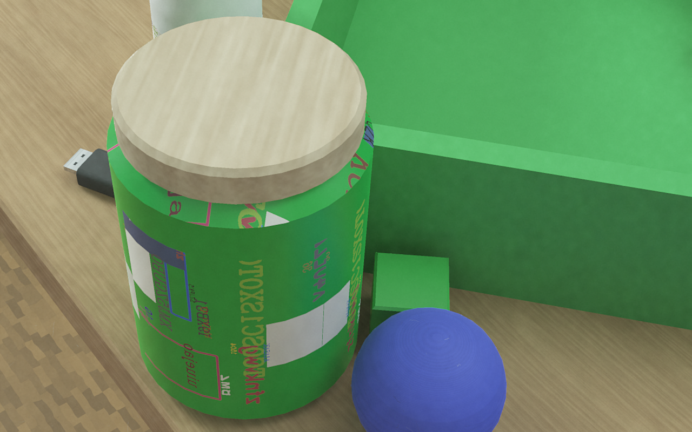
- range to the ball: 345mm
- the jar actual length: 149mm
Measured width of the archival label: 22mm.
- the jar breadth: 85mm
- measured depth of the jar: 311mm
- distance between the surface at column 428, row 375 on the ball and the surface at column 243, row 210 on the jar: 89mm
